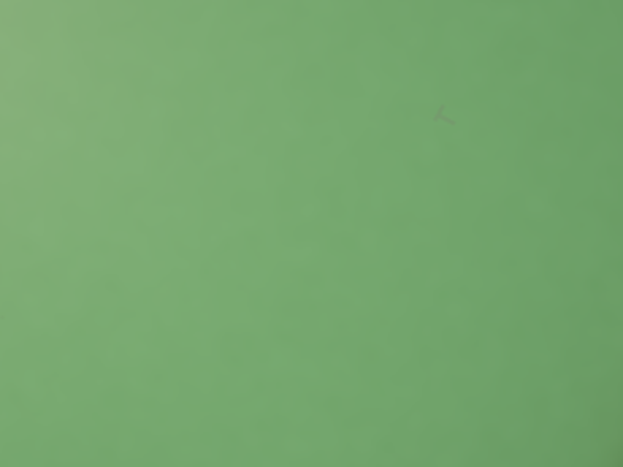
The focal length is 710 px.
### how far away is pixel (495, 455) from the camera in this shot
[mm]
The depth is 112 mm.

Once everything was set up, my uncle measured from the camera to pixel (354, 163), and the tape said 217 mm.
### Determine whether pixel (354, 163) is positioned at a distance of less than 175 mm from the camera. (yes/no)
no

